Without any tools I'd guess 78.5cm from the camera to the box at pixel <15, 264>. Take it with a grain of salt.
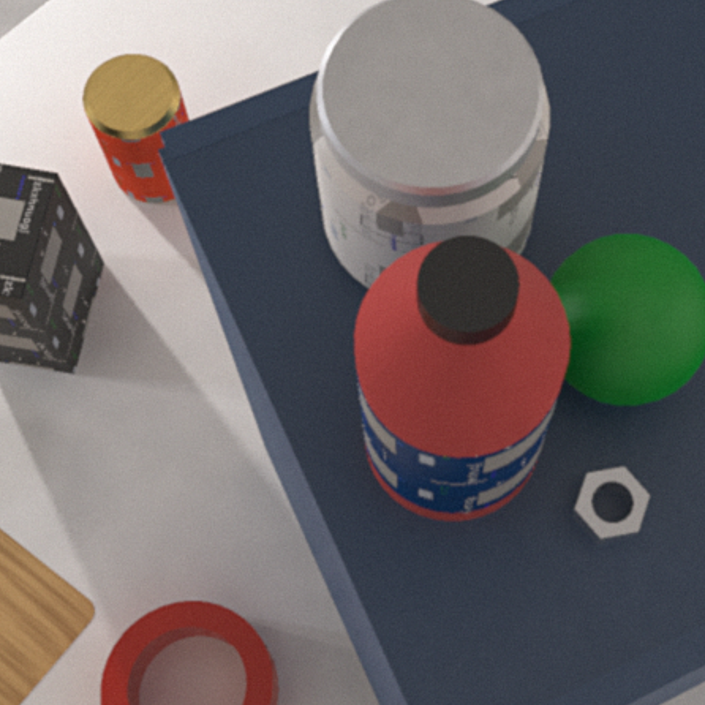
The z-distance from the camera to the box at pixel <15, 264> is 98.5cm.
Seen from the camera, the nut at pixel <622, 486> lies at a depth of 60.8cm.
